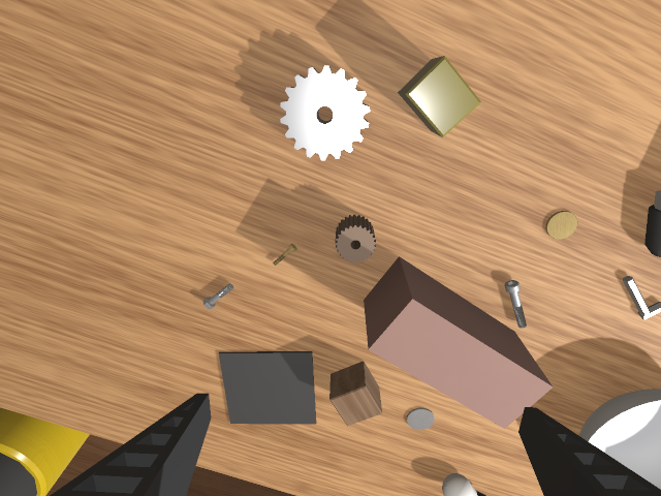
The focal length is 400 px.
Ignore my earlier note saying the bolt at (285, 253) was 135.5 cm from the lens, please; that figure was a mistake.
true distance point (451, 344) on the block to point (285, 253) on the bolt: 12.1 cm
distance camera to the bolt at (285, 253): 27 cm
